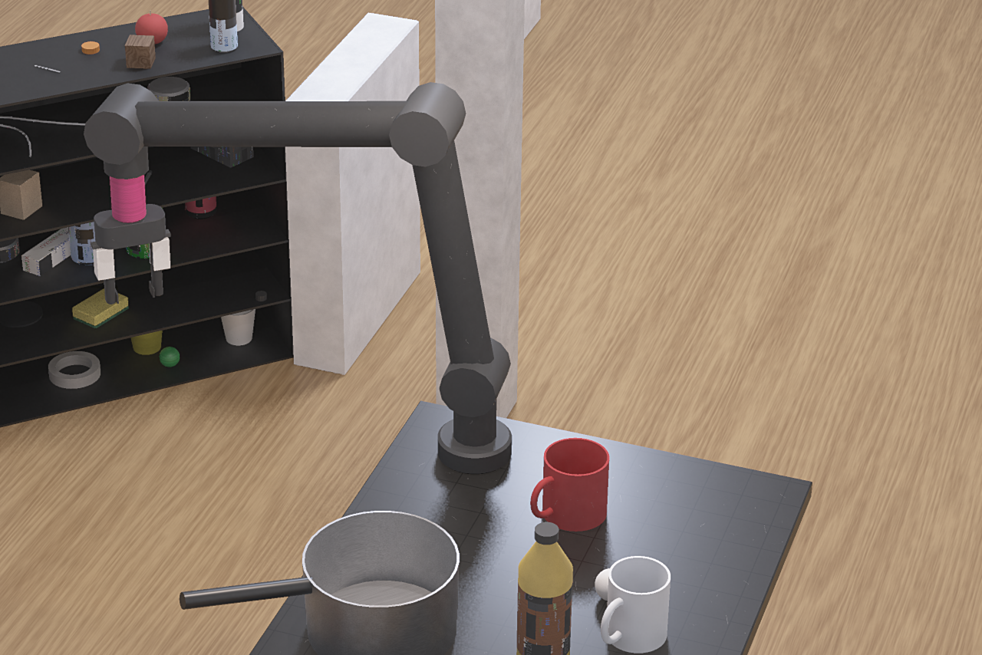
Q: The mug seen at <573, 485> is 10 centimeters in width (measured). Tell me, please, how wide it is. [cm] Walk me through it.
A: Real size = 10.0 cm (as stated)
There's nothing to calculate: the width is 10.0 cm.
